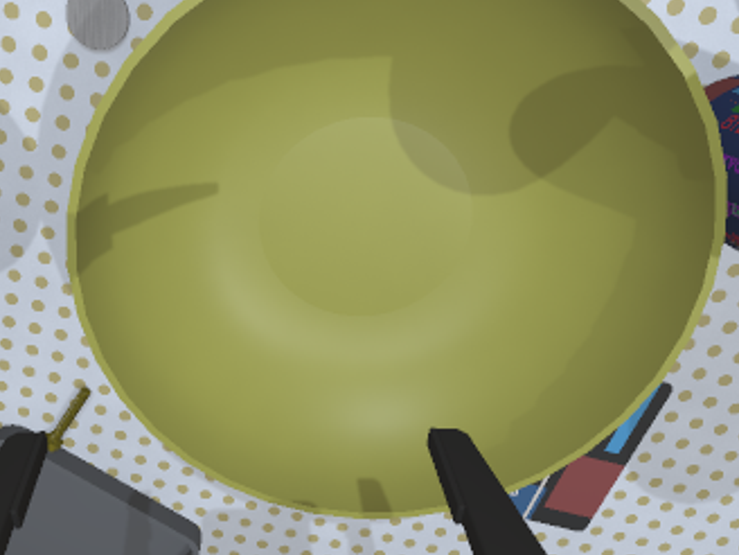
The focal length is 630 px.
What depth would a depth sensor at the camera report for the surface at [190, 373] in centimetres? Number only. 23.7
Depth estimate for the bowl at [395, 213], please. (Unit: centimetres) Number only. 24.5
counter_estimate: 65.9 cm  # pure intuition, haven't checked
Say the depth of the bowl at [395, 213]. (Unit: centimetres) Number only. 24.5
